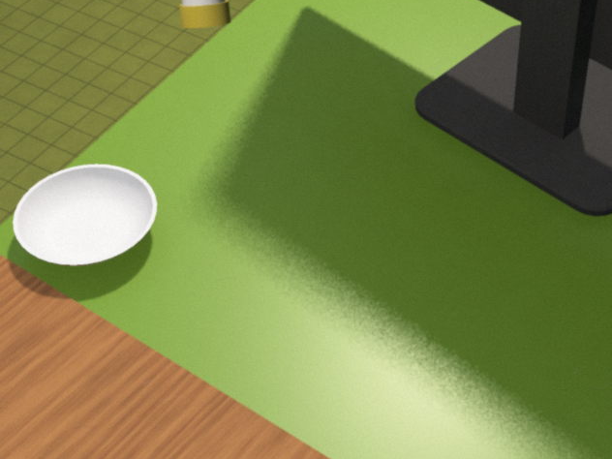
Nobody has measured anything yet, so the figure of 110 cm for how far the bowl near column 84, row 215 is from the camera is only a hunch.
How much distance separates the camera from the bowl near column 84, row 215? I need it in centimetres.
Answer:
102.5 cm
